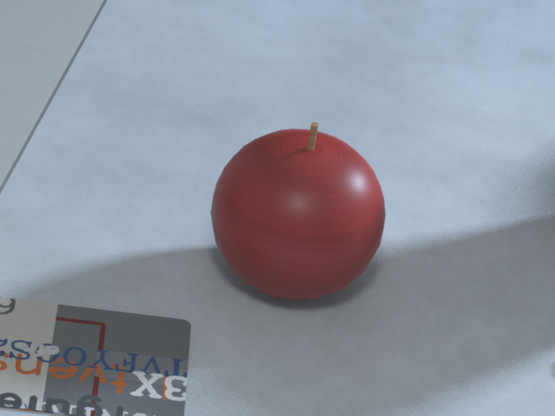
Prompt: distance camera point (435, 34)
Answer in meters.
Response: ~0.902 m

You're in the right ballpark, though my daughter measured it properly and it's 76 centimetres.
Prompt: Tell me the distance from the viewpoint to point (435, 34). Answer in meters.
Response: 0.76 m

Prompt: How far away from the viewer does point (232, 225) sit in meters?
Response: ~0.605 m

